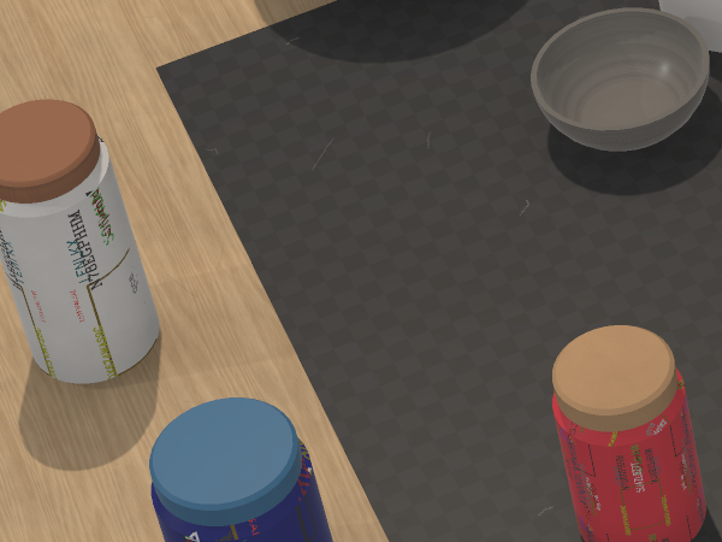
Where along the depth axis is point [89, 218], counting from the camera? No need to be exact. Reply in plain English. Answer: I'd say 2 m.
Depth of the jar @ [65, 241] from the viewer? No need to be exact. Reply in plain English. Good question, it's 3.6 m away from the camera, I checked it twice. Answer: It's 3.6 m.
